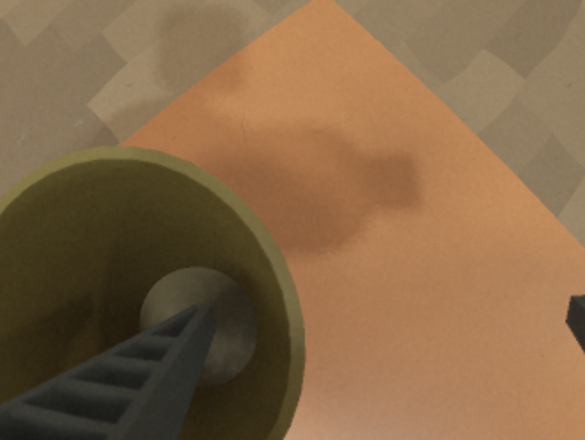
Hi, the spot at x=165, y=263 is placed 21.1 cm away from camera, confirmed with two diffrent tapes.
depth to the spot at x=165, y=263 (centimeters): 21.1
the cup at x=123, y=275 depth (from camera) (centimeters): 19.1
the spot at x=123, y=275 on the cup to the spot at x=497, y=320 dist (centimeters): 18.4
